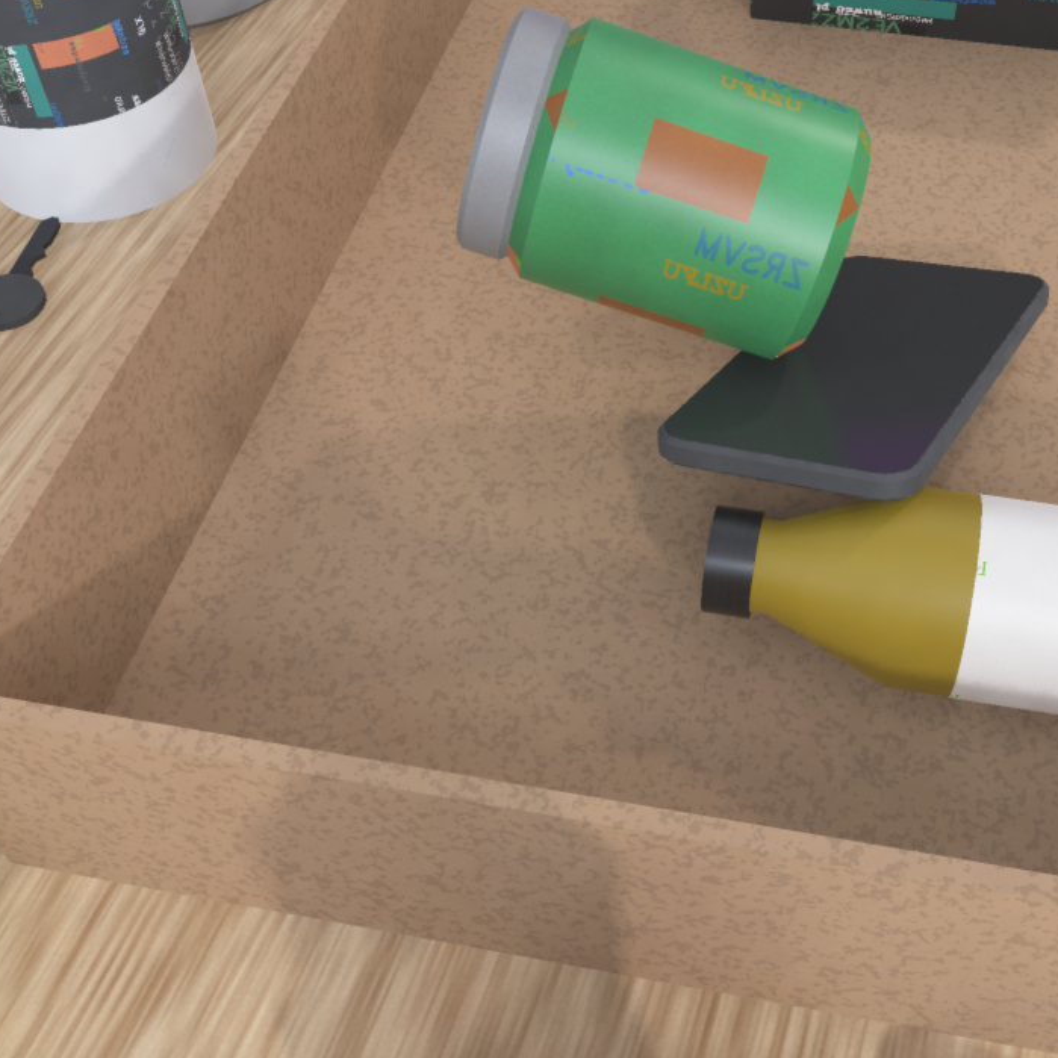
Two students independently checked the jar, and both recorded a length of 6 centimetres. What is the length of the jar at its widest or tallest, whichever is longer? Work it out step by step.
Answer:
Physical size ~ 6.0 cm (from the question)
No estimate is needed, so the answer is 6.0 cm.
